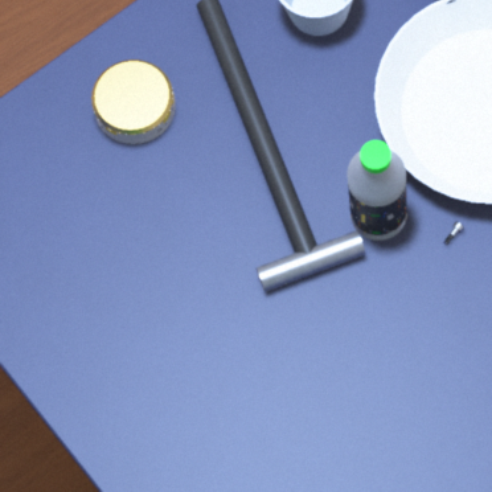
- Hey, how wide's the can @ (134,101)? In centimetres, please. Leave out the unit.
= 8
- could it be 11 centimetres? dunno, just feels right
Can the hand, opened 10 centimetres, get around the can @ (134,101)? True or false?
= true
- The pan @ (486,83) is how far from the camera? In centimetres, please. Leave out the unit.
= 266
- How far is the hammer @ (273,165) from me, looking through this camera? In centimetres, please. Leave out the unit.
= 260
